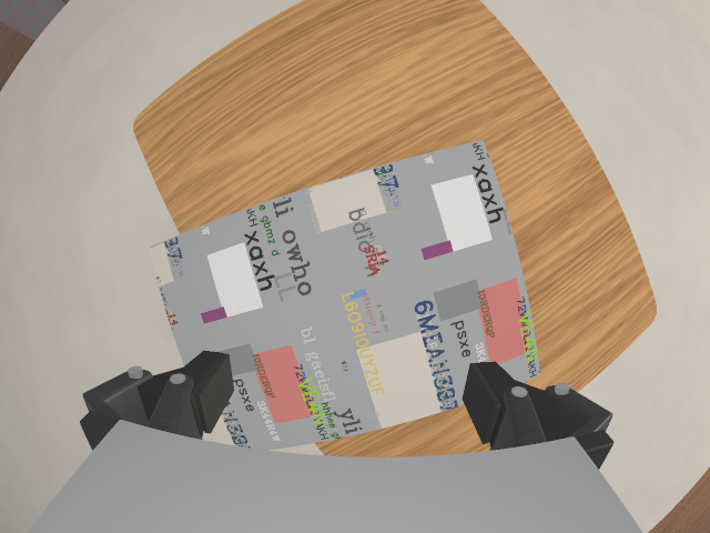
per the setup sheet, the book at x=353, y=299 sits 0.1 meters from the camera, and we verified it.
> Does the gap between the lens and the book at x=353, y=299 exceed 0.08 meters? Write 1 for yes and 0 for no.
1
